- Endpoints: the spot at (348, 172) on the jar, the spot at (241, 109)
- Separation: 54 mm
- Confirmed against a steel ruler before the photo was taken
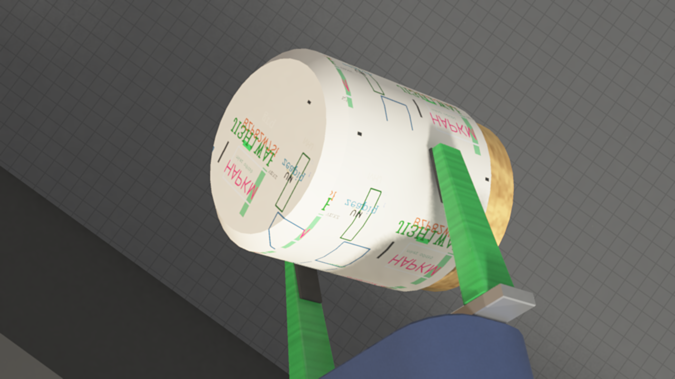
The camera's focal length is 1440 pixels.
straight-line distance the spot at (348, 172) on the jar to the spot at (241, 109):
54 mm.
